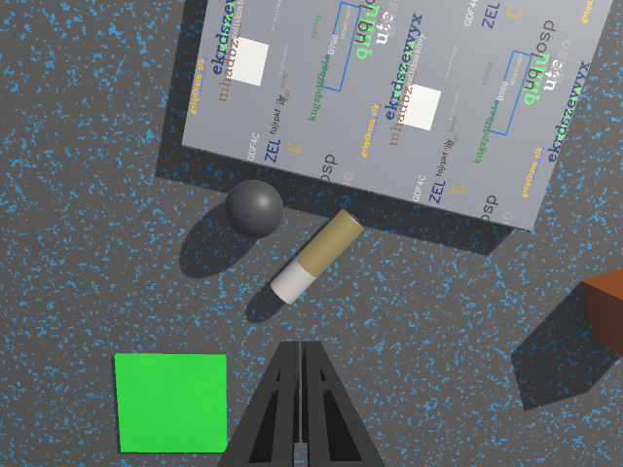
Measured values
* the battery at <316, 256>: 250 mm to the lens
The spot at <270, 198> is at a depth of 232 mm.
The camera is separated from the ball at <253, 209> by 227 mm.
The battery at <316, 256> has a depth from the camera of 250 mm.
